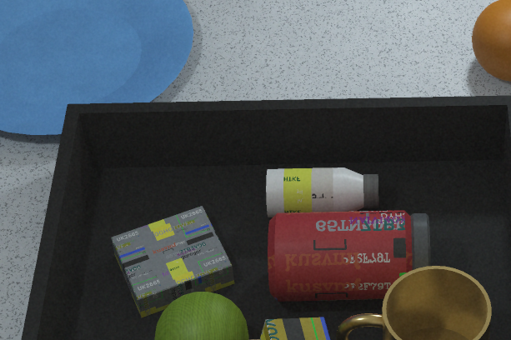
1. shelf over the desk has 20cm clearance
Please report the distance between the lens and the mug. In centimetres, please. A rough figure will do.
116cm.
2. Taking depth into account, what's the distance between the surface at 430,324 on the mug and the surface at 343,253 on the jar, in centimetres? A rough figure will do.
10cm.
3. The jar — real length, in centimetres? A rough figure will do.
13cm.
